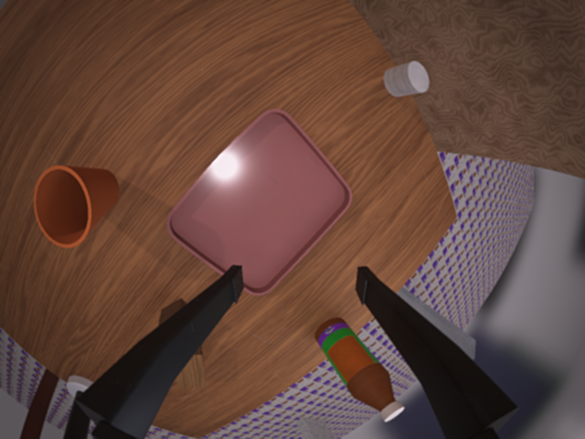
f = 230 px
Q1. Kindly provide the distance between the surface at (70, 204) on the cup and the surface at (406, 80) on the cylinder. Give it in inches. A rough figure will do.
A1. 16

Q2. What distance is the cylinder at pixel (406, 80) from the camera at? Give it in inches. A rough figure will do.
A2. 9

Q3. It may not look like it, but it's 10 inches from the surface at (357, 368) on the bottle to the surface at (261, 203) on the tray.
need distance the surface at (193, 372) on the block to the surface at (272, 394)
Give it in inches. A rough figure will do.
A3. 9

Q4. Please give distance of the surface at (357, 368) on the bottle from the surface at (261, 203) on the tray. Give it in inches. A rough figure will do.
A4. 10

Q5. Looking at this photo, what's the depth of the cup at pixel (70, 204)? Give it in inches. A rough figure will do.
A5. 6

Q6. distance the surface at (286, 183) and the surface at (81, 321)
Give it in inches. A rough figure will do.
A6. 14

